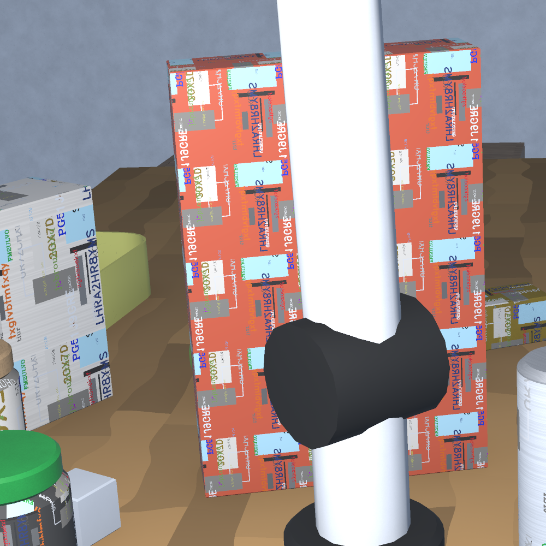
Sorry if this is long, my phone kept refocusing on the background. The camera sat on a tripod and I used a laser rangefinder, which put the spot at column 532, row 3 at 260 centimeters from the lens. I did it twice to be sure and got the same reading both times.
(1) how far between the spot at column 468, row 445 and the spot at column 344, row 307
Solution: 17.6 centimeters
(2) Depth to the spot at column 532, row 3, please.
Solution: 260 centimeters
